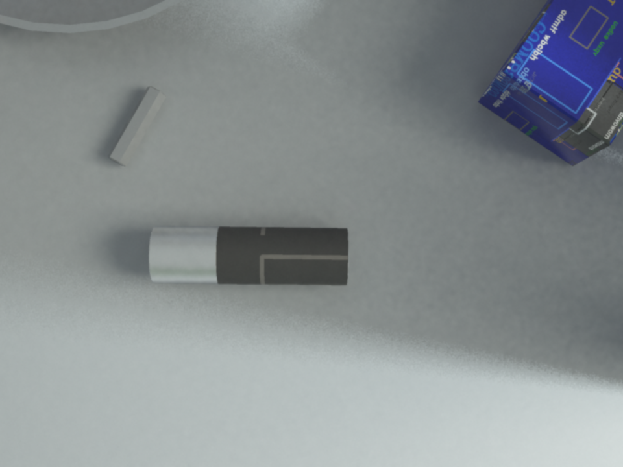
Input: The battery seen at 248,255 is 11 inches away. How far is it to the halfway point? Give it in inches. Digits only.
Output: 5.5
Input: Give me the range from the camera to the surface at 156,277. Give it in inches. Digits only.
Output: 11.1
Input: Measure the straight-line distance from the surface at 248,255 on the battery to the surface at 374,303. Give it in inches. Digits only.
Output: 2
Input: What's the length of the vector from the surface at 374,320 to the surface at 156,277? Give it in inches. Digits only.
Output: 3.2
